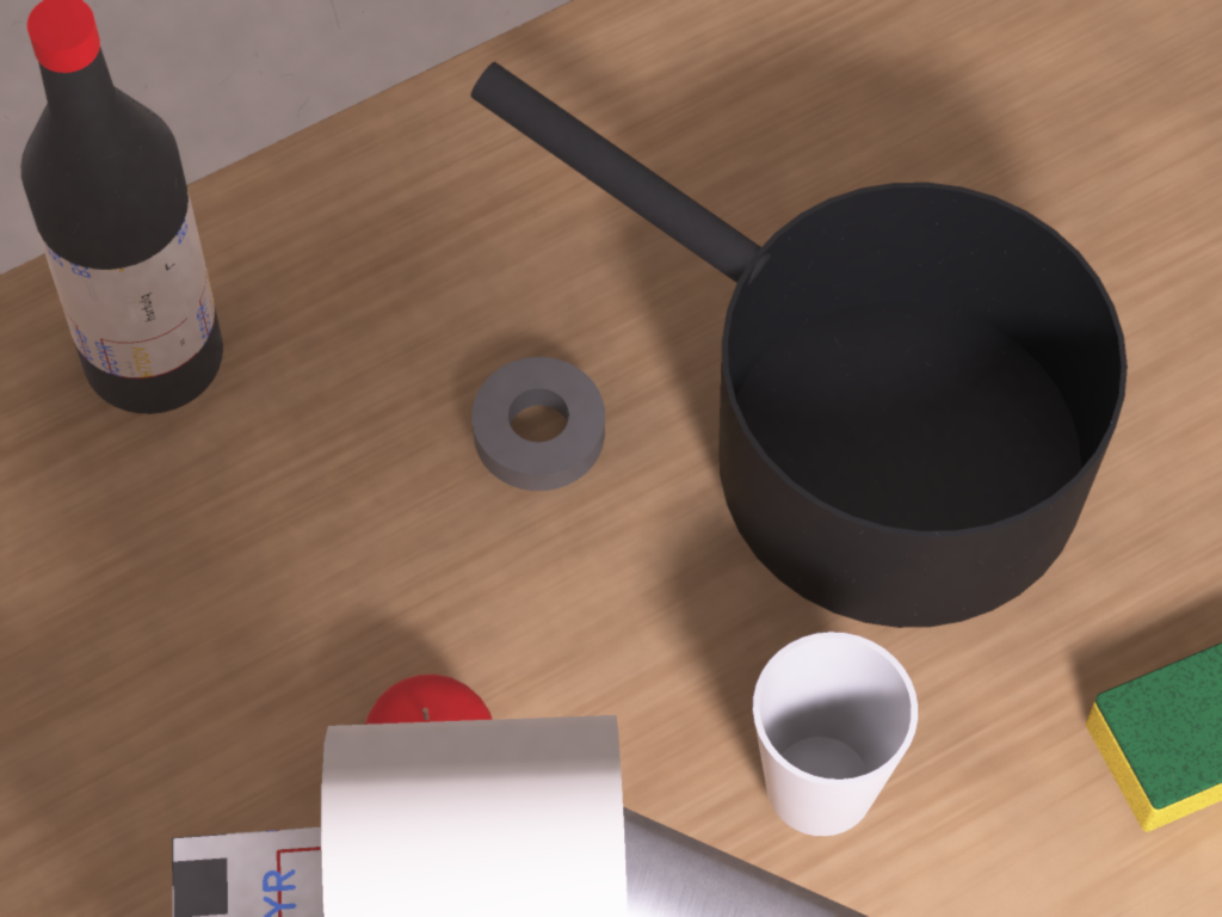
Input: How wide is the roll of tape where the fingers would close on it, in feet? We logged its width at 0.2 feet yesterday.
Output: 0.2 feet
